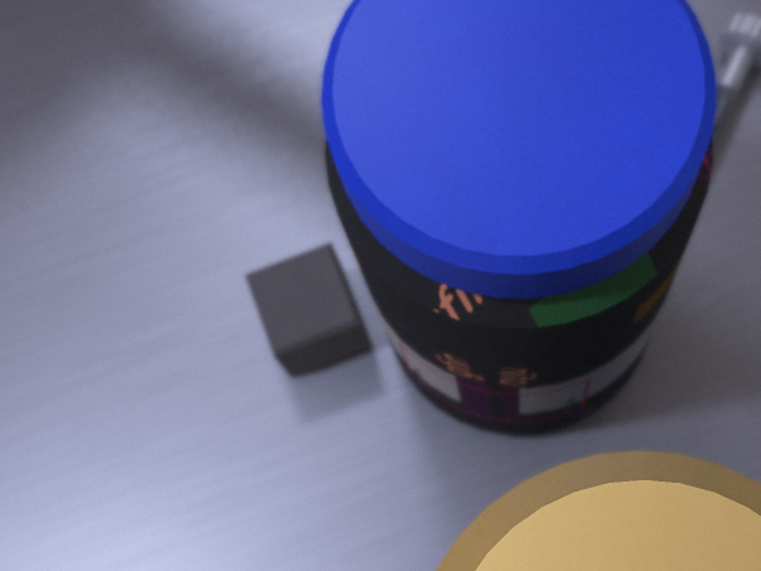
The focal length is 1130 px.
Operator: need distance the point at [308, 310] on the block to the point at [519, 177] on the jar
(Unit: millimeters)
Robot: 103 mm
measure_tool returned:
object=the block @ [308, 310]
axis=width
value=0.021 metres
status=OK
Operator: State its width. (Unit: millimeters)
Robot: 21 mm
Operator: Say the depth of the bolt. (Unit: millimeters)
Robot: 279 mm
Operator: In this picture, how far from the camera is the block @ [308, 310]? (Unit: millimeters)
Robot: 253 mm
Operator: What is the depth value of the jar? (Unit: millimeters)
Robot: 160 mm
